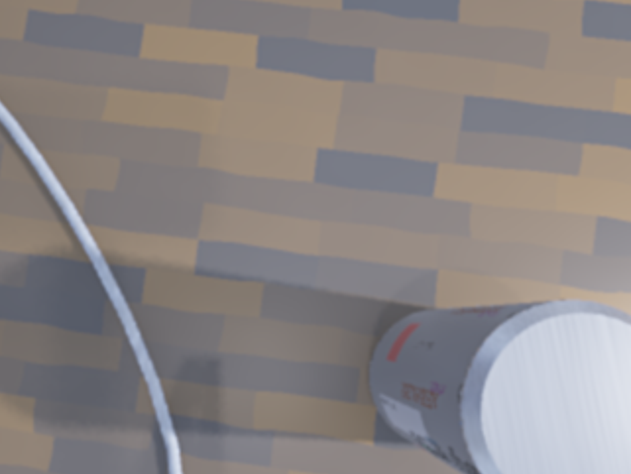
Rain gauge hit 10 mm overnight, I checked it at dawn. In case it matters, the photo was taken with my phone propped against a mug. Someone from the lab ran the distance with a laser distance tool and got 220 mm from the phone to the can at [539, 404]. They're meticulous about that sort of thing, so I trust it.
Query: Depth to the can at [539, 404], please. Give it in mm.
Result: 220
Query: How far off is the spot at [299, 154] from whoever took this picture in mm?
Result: 371
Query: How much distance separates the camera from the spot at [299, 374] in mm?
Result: 352
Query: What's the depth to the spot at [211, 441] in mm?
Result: 338
